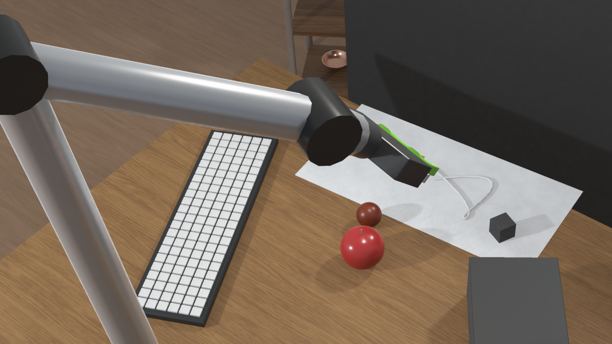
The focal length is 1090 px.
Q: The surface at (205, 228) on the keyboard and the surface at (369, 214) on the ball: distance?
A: About 27.8cm.
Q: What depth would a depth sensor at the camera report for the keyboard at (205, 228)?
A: About 184.5cm.
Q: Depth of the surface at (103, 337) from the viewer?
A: About 171.5cm.
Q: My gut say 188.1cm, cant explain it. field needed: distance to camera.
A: About 171.5cm.
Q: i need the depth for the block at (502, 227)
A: About 178.6cm.
